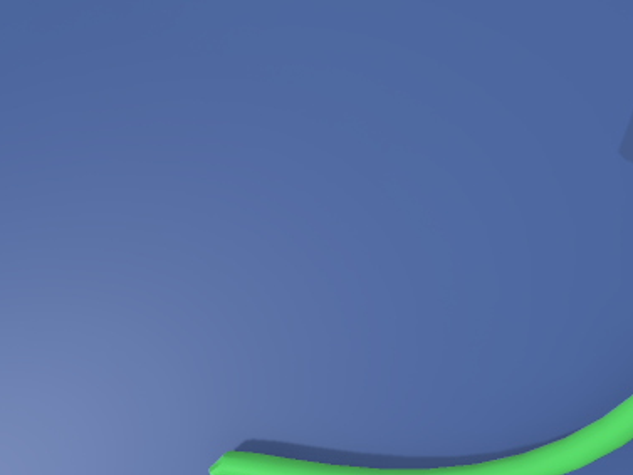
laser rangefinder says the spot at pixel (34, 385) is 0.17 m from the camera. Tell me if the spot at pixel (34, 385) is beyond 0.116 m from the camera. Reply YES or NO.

YES.

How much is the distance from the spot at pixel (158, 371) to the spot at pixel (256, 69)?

It comes to 0.062 m.

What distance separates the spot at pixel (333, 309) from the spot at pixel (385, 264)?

I get 0.013 m.

